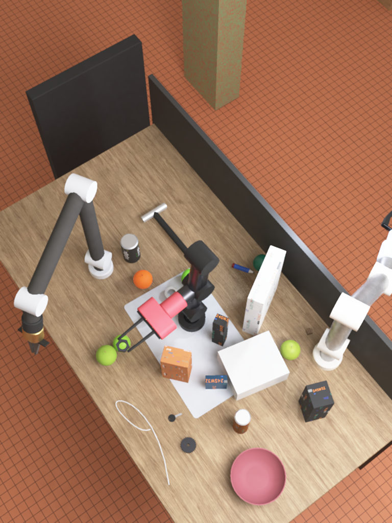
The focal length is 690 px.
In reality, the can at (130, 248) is 0.06 meters wide.
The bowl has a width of 0.18 meters.
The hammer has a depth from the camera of 2.66 meters.
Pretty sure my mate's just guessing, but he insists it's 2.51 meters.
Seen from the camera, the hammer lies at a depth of 2.66 meters.
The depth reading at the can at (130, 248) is 2.5 meters.
